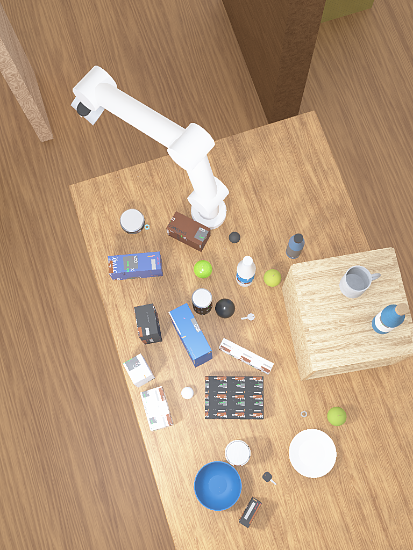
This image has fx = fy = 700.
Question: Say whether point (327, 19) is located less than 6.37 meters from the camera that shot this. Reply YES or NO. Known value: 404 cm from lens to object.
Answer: YES

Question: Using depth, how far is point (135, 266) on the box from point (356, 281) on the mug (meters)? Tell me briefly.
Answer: Going straight from point (135, 266) on the box to point (356, 281) on the mug covers 0.82 meters.

